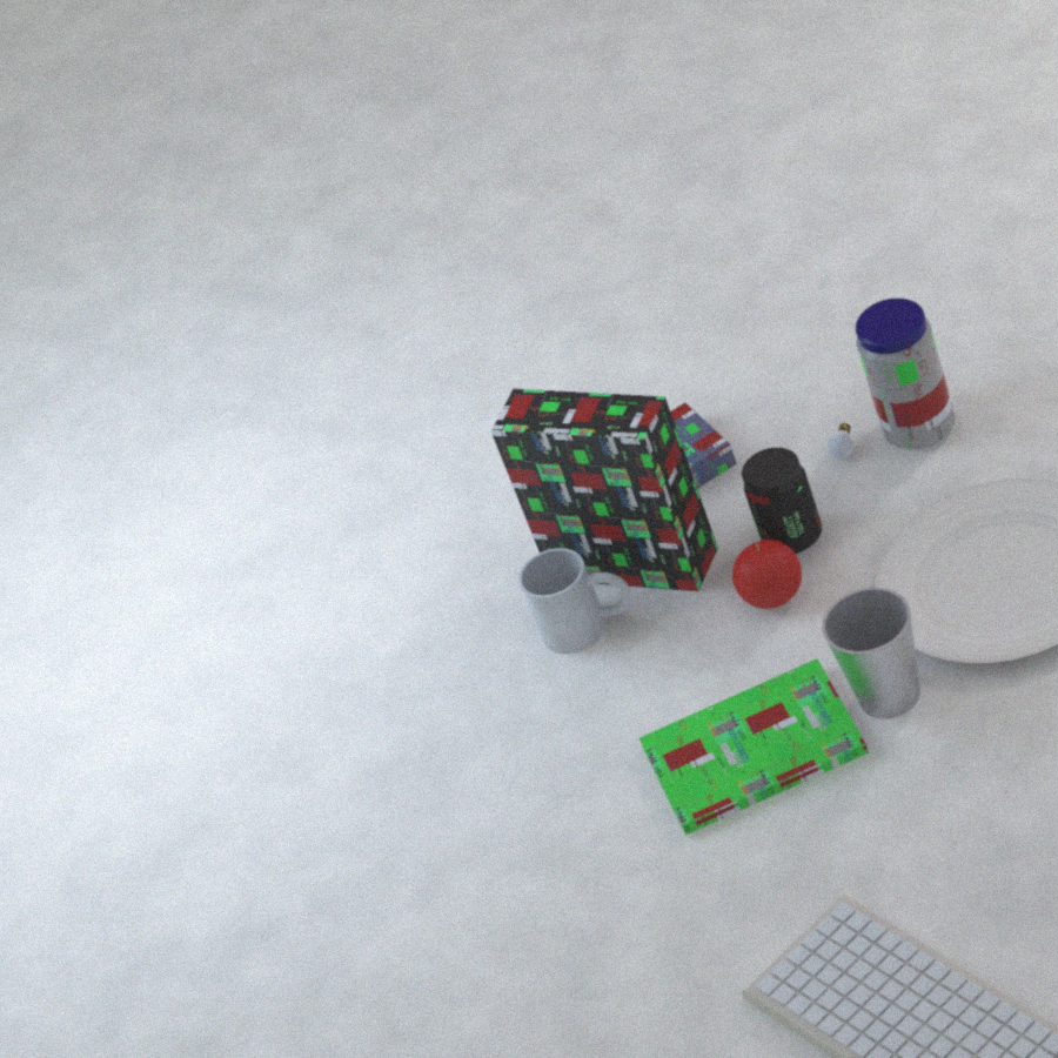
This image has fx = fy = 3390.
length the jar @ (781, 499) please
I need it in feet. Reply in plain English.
0.3 feet, roughly.

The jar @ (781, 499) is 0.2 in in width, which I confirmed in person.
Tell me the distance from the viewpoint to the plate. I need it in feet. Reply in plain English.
That's 10.5 feet.

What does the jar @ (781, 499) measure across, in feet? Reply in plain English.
It looks closer to 0.2 feet, so I'd double-check that 0.2 in.

